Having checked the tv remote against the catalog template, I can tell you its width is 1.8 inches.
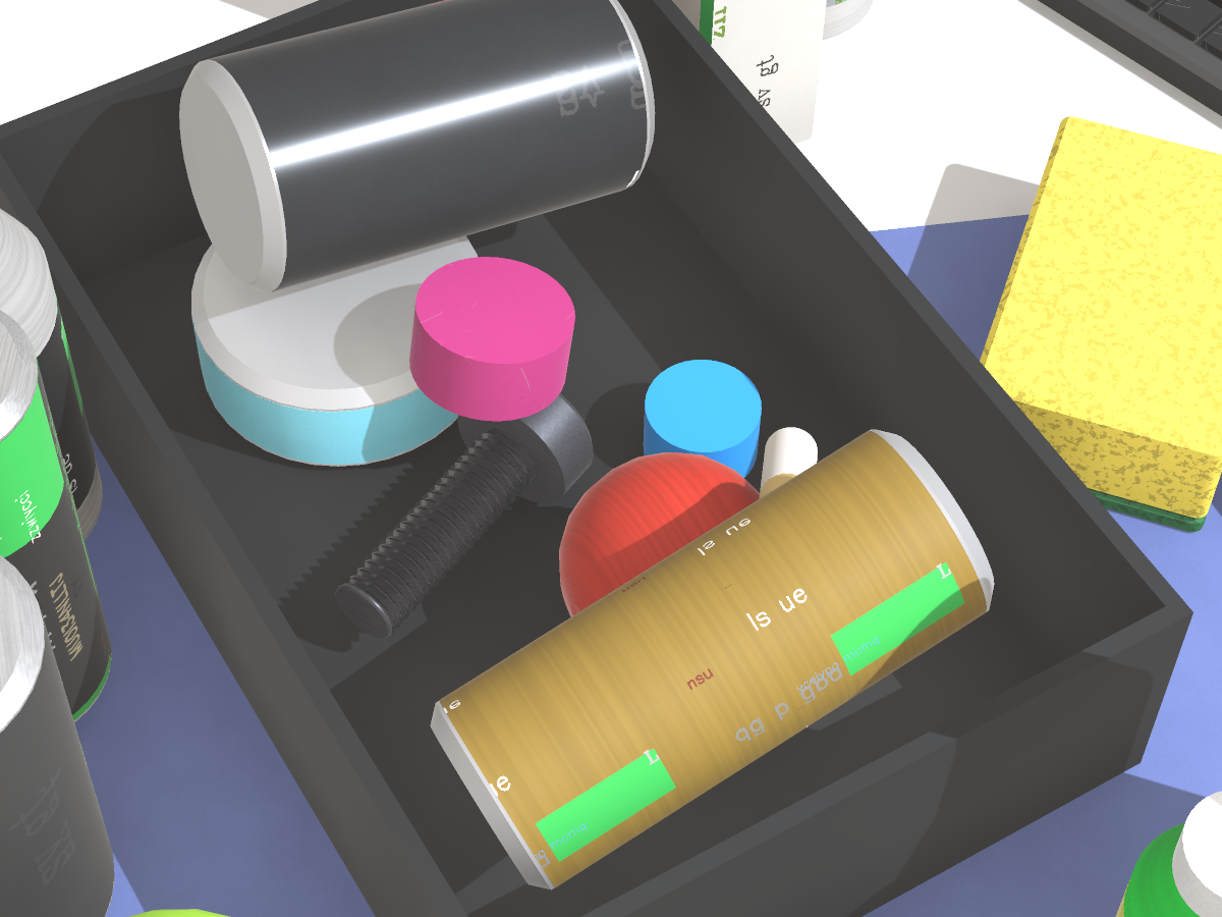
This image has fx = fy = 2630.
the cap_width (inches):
1.7
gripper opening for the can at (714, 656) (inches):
2.1
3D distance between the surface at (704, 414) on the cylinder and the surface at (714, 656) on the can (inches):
5.8
